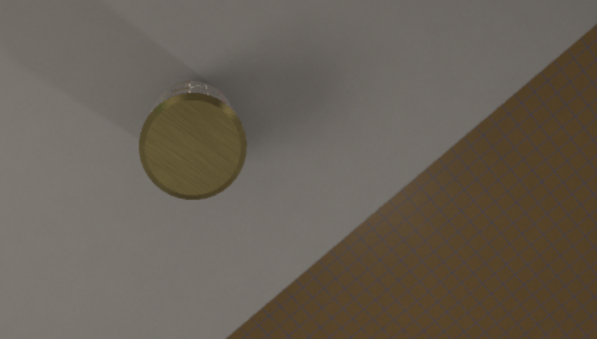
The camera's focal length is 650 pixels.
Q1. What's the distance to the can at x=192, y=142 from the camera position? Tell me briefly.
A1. About 15.2 in.

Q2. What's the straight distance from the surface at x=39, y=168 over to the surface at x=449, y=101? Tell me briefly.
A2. roughly 12.9 in

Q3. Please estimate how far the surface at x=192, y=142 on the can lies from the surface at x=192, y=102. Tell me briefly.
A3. Roughly 0.9 in.

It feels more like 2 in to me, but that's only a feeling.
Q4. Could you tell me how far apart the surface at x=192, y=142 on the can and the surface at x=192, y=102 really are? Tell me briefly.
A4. 0.9 in

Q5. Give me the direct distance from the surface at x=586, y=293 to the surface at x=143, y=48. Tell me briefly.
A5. Roughly 50.9 in.

